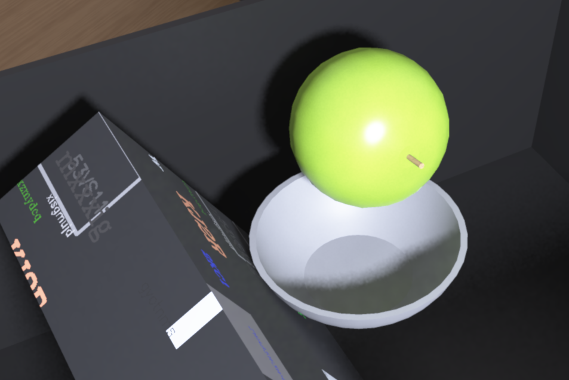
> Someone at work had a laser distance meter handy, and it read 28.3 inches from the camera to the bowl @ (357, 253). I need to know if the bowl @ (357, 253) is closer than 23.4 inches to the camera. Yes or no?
No
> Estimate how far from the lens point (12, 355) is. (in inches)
Approx. 30.5 inches
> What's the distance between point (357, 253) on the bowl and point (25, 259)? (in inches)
Approx. 8.7 inches
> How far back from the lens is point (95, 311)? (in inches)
Approx. 21.9 inches
